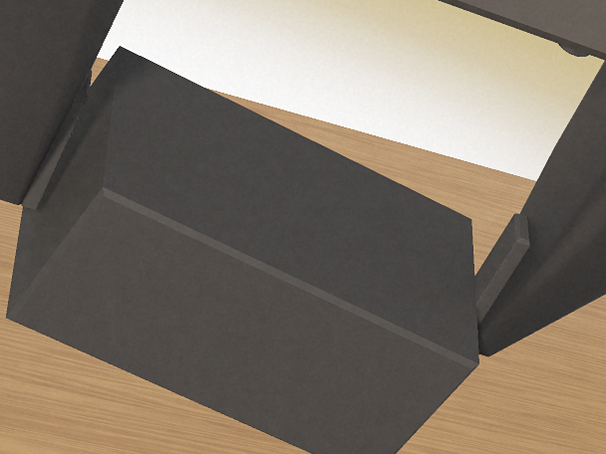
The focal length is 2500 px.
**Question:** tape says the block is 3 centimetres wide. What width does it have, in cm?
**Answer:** 3 centimetres

